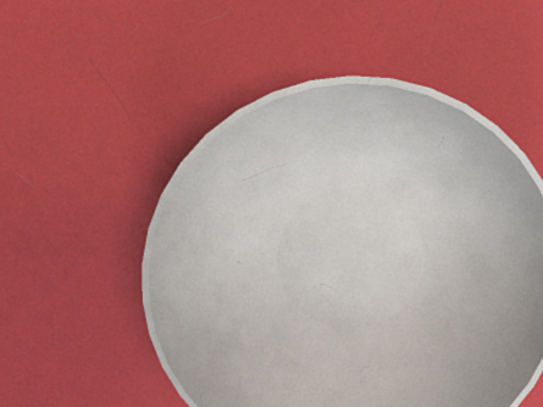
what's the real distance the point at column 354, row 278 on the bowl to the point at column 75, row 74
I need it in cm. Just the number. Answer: 17.9
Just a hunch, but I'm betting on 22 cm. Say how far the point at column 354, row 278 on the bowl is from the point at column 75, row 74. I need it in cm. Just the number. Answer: 17.9
